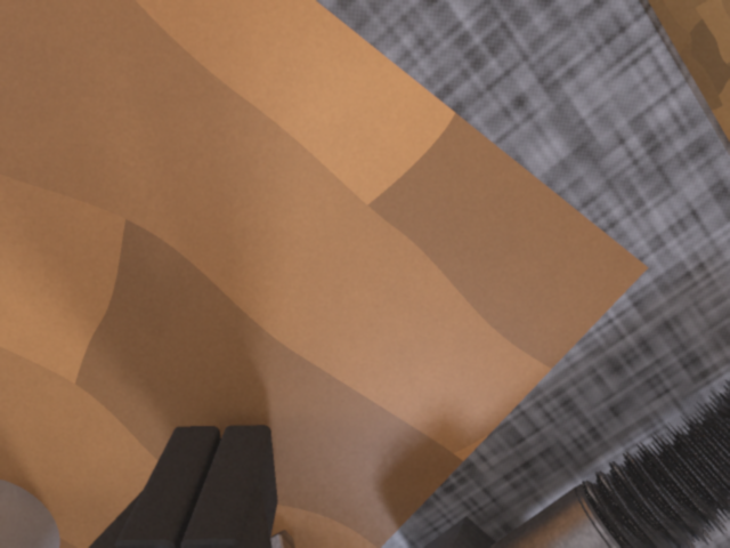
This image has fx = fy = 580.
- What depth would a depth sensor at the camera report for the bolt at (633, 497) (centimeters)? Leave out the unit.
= 10.3
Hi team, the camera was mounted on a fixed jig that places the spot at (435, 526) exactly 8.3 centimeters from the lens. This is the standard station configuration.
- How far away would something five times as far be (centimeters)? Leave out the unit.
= 41.5
